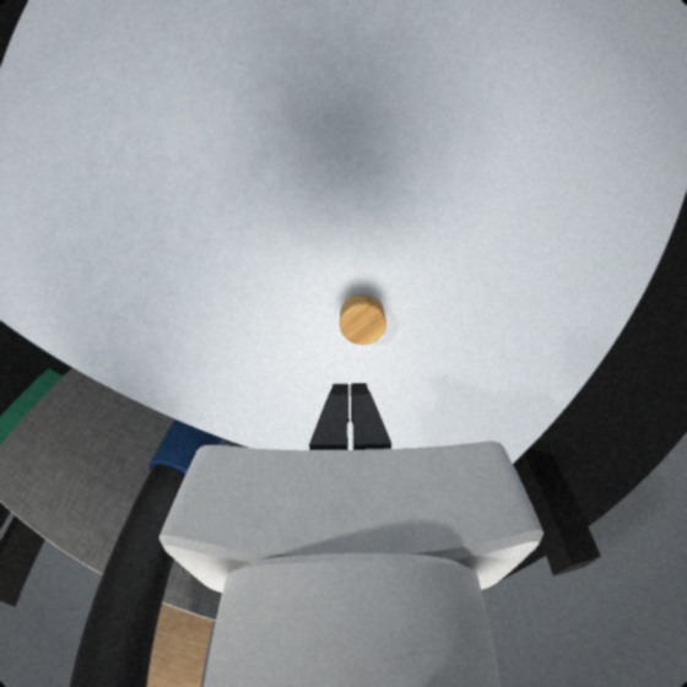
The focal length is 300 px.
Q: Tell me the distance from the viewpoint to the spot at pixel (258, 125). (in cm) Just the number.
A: 17.3
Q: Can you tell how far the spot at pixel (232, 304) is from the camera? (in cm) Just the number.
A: 24.5
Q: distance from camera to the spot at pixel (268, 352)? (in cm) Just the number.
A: 26.9
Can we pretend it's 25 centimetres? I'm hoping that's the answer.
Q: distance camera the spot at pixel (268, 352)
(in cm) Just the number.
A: 26.9
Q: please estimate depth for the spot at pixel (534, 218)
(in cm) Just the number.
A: 20
